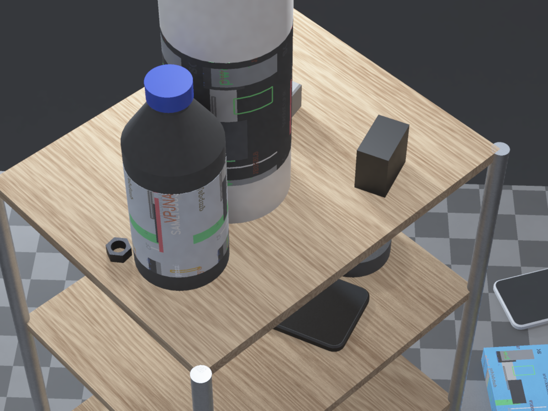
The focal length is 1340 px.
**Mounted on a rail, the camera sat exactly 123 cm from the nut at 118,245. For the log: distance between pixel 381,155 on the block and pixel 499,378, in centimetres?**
76 centimetres

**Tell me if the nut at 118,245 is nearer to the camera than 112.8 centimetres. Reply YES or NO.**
NO

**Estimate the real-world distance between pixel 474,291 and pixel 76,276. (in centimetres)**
80 centimetres

